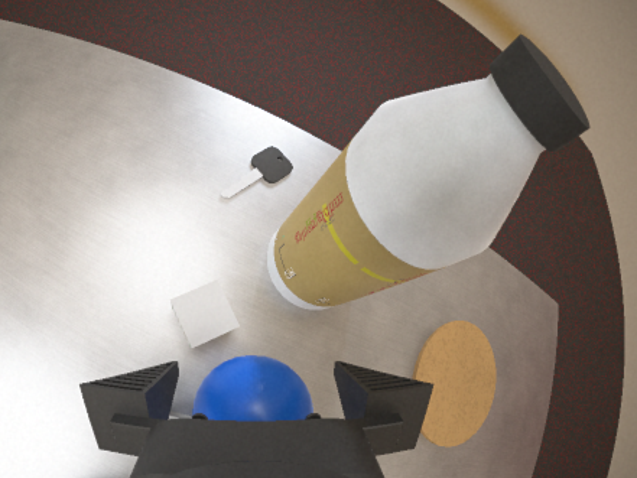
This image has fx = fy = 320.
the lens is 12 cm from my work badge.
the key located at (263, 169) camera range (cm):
21
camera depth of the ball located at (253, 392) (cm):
12
